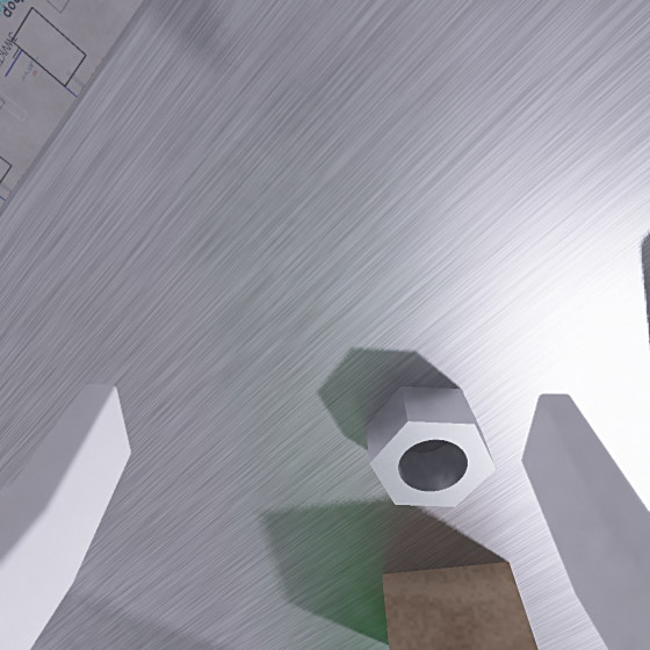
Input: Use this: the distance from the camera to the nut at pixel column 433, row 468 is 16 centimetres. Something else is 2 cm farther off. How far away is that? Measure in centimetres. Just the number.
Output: 18
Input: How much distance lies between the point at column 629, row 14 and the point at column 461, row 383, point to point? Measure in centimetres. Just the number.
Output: 9.2
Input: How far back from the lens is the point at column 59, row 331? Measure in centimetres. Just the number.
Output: 14.6
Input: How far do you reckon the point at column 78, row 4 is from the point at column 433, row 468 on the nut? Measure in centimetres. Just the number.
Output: 71
